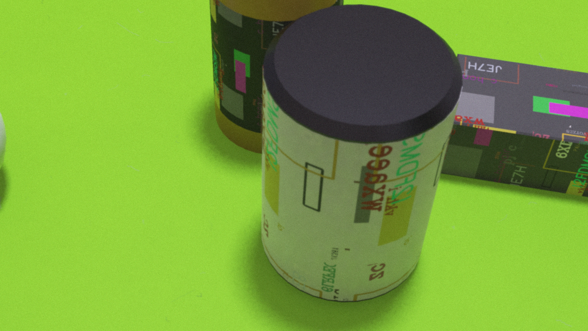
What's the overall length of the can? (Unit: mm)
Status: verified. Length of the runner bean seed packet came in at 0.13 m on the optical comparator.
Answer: about 126 mm
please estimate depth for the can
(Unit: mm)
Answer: about 297 mm
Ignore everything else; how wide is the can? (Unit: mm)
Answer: about 71 mm
